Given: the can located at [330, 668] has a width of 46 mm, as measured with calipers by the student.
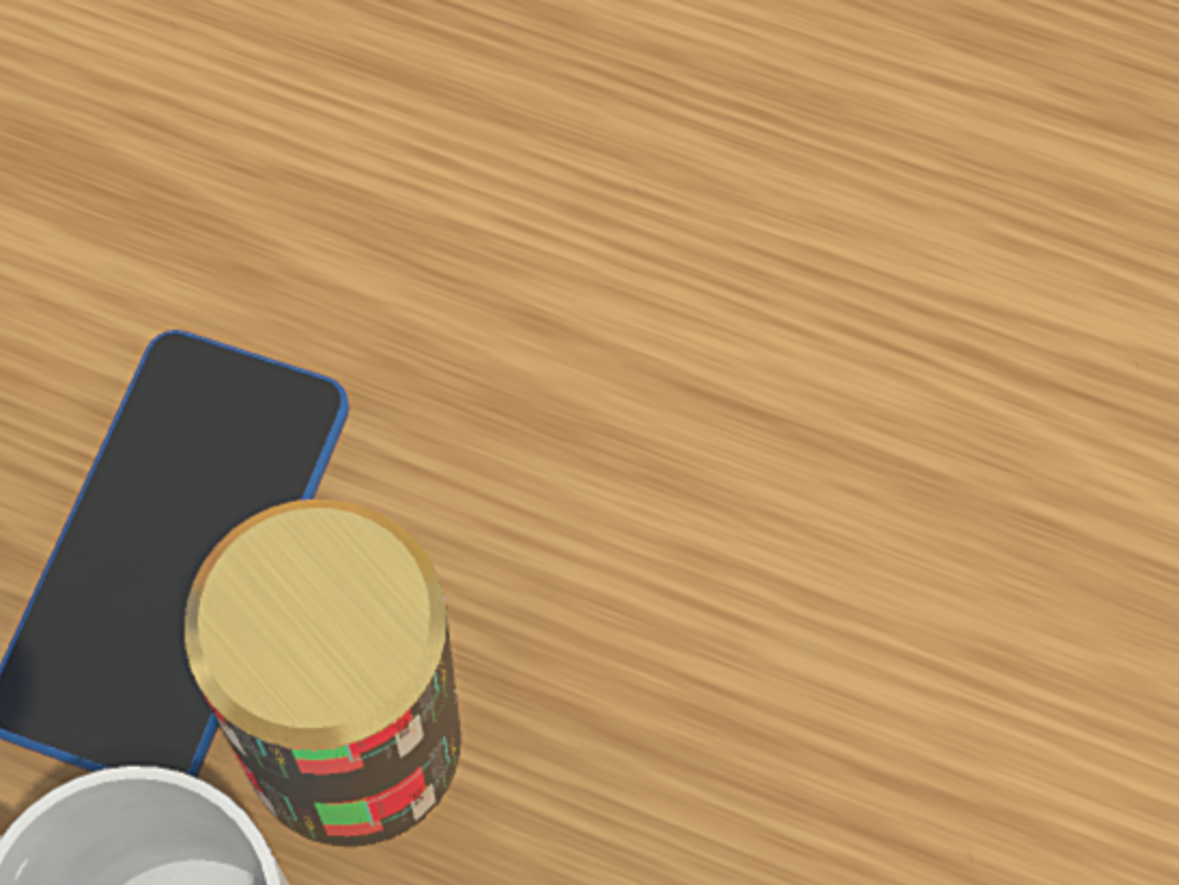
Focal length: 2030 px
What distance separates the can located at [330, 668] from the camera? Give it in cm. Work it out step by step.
Physical span ≈ 4.6 cm (from the question)
Edges: (223, 727), (446, 615)
Apparent span = √((446 - 223)² + (727 - 615)²) = 250 px
Depth = focal length × physical span / apparent span = 2030 × 4.6 / 250 = 37.4 cm
